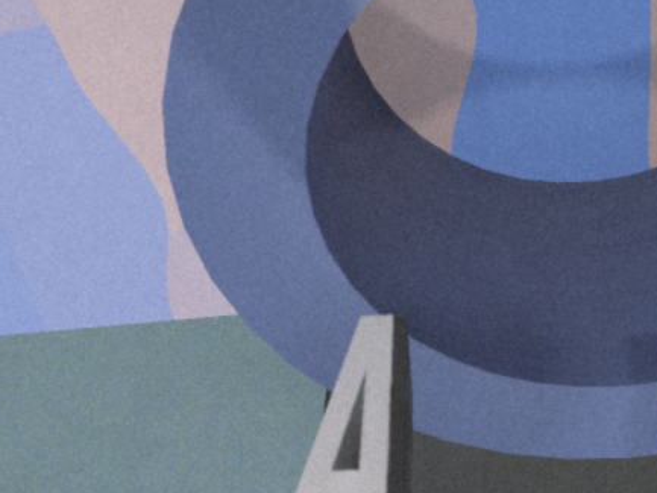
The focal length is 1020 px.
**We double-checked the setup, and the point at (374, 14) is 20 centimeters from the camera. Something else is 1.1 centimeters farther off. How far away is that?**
21.1 centimeters

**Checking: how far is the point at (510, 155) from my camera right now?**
21.9 centimeters

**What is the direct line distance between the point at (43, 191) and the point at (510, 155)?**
10.6 centimeters

